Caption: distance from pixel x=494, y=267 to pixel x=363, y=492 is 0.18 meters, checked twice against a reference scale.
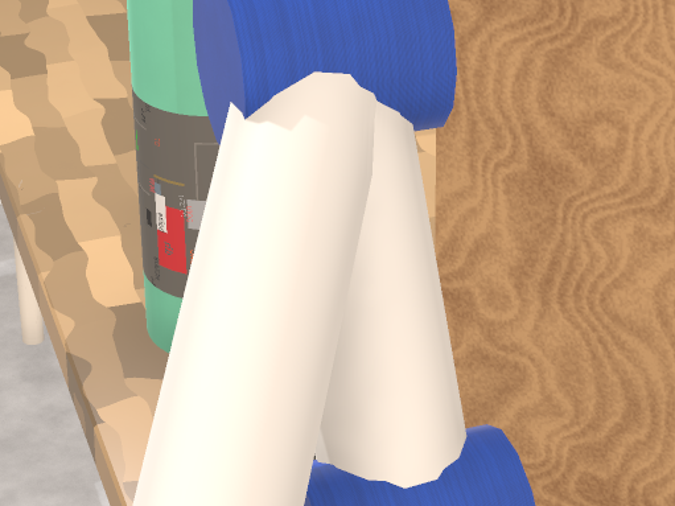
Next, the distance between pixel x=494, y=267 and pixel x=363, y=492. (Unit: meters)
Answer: 0.18 meters.
